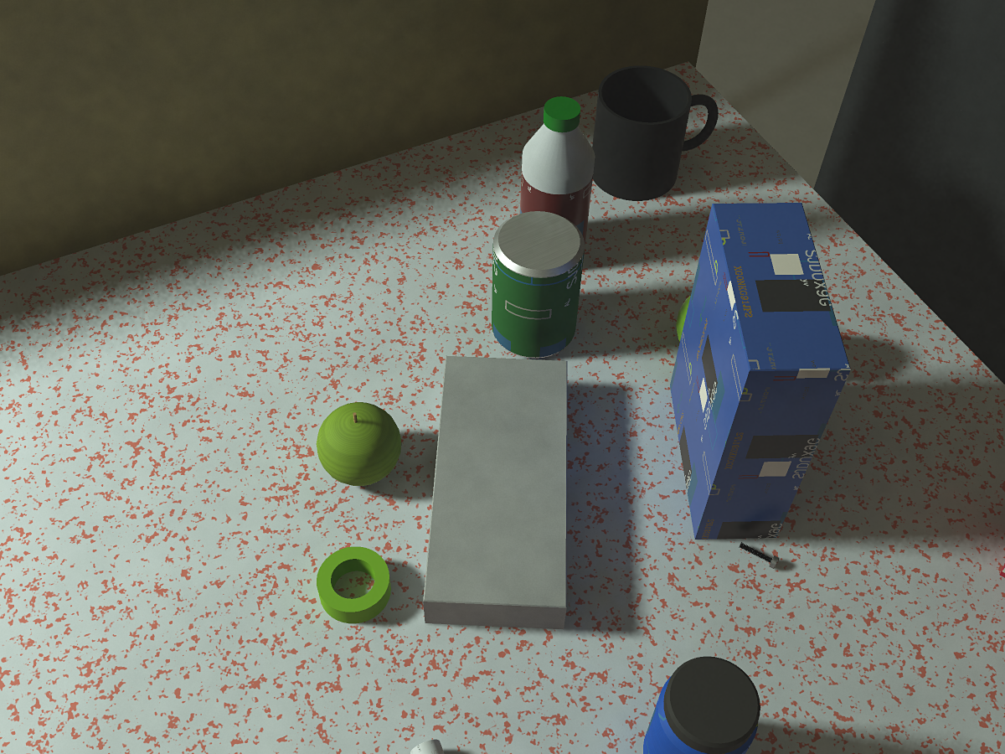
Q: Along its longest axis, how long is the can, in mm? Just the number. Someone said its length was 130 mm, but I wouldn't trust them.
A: 124
